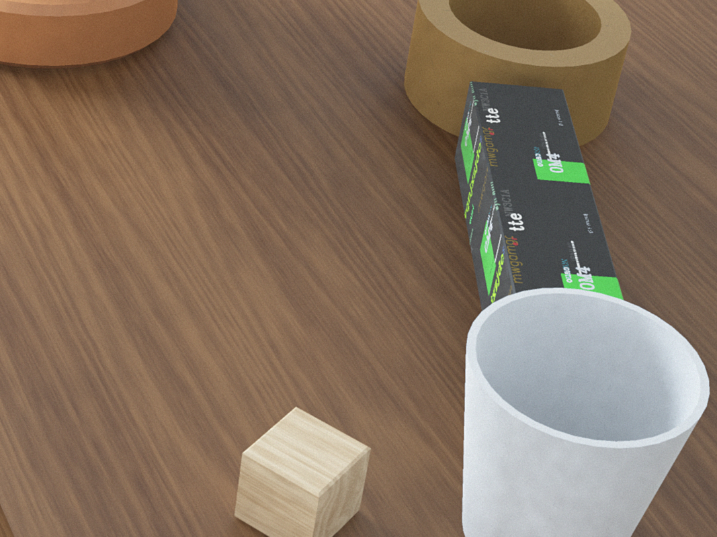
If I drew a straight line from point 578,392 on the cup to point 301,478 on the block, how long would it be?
about 110 mm
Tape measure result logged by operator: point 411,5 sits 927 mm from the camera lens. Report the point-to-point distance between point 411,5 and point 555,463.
about 436 mm
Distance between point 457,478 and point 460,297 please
about 112 mm
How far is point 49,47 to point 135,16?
about 45 mm
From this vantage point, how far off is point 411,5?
927 mm
